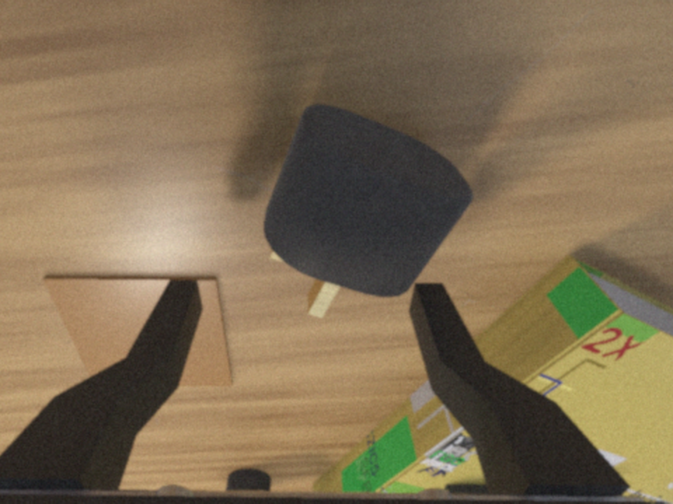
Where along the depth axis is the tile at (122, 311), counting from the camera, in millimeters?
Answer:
137 mm
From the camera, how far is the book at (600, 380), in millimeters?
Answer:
134 mm
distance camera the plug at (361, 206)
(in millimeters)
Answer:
79 mm
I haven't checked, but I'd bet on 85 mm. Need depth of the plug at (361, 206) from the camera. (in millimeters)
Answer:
79 mm
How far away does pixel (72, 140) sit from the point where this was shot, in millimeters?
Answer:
103 mm
